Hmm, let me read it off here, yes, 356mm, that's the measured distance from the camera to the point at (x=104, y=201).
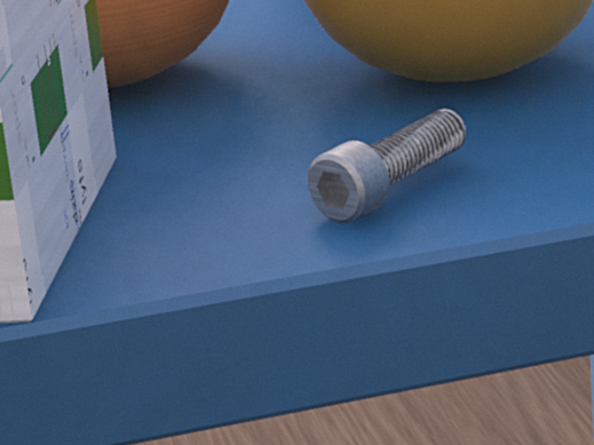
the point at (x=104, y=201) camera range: 356mm
